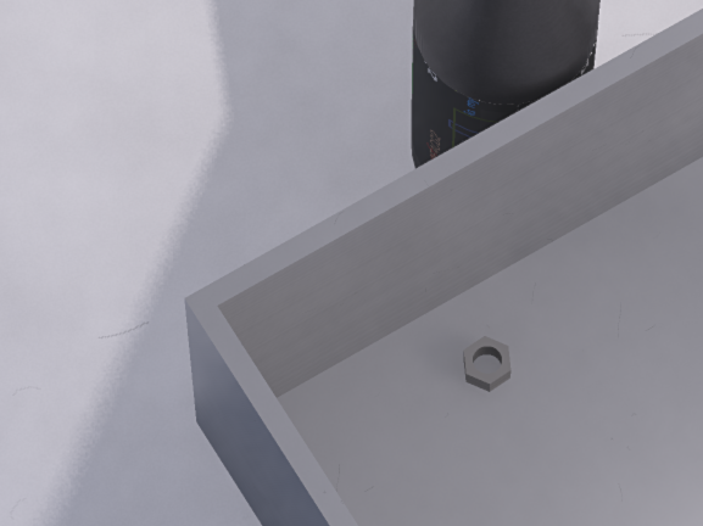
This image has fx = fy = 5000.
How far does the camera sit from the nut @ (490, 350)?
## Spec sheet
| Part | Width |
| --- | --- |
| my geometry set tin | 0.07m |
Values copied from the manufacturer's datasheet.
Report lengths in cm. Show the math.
Real size ≈ 1.6 cm
Edges: (464, 364), (509, 364)
Size in the image = 509 − 464 = 45 px
Depth = focal length × real size ÷ size in the image = 5000 × 1.6 ÷ 45 = 177.8 cm
